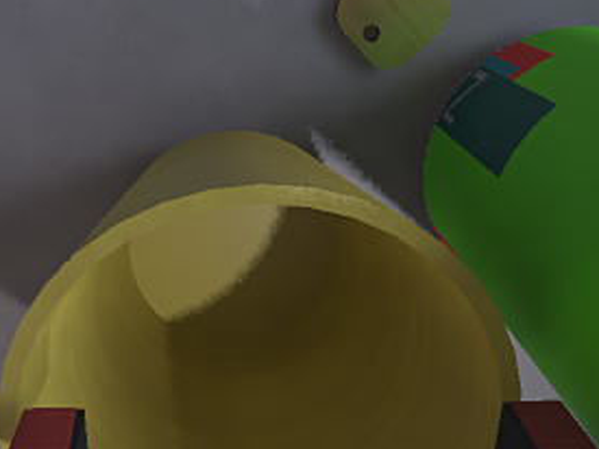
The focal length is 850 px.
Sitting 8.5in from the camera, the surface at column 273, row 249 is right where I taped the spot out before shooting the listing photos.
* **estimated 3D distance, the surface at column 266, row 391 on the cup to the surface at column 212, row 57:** 3.2in
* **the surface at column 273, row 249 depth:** 8.5in
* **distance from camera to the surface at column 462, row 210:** 7.2in
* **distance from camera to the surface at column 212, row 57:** 8in
